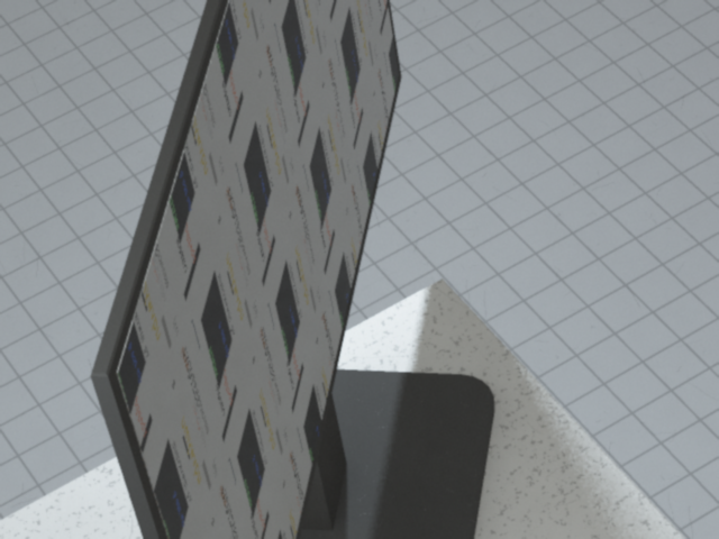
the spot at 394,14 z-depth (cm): 296
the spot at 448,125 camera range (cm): 281
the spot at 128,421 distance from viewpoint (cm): 107
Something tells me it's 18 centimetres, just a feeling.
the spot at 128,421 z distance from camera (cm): 107
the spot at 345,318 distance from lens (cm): 151
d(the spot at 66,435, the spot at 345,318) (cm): 110
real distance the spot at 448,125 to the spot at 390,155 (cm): 8
